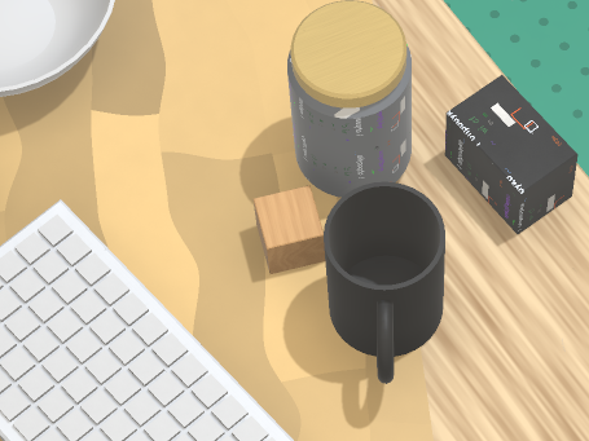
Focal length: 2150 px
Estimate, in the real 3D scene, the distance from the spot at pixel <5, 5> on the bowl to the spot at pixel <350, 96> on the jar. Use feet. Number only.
1
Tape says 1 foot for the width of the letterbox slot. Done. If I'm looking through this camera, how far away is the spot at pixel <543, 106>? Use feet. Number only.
7.2
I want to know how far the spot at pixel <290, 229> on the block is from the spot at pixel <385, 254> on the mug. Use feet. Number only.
0.2
